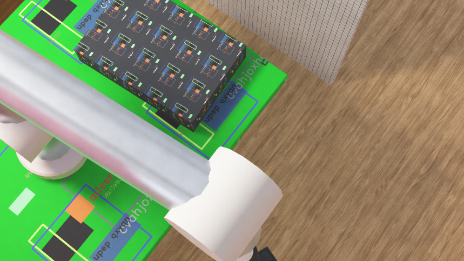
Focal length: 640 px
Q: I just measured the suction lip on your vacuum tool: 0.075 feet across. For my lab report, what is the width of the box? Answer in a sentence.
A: That'd be about 0.7 feet.
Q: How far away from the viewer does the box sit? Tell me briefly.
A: Estimated at 4.1 feet.
